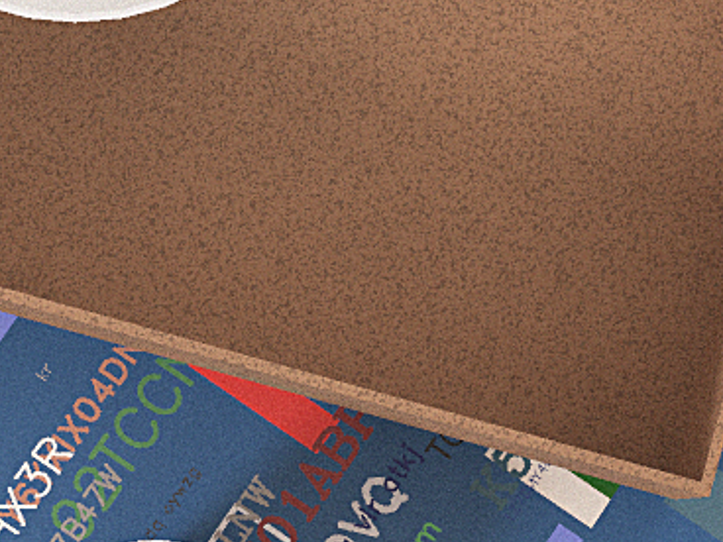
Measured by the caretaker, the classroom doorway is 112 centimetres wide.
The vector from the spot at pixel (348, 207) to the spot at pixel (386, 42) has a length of 7 centimetres.
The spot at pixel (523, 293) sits 112 centimetres from the camera.
